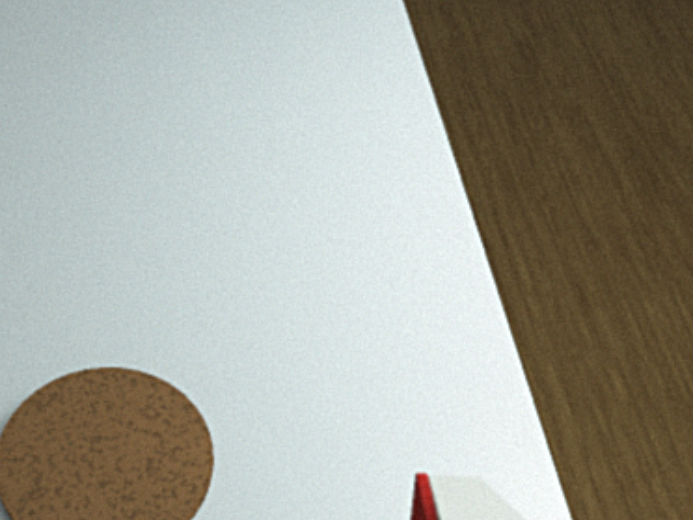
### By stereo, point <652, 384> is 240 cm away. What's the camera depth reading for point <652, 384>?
240 cm

